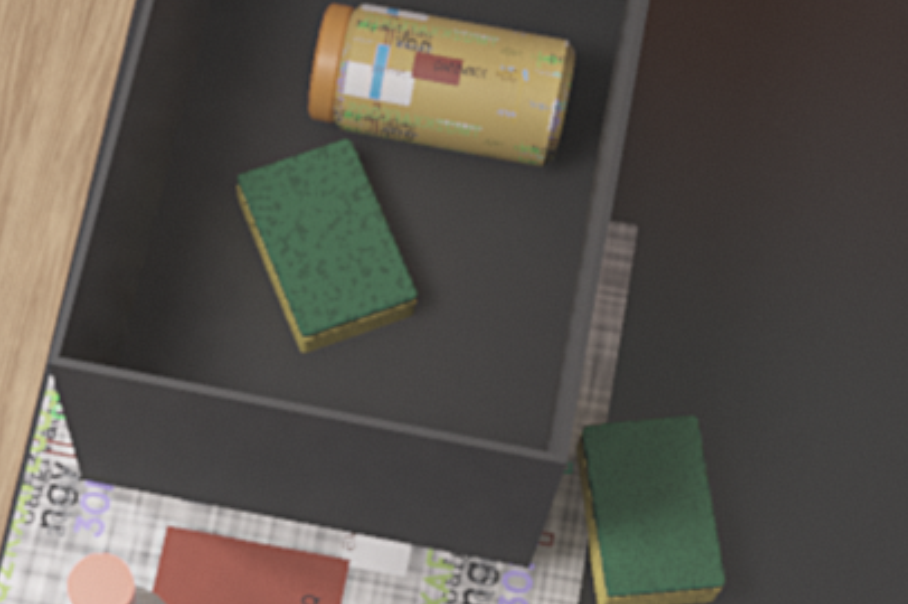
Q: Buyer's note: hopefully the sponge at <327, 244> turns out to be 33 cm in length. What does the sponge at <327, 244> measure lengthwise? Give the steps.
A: Distance ≈ 120.6 cm
Opposite edges: (291, 156), (363, 332)
Span in the image = √((363 - 291)² + (332 - 156)²) = 190 px
Focal length ≈ 2070 px
True span = distance × span in the image / focal length = 120.6 × 190 / 2070 = 11.1 cm
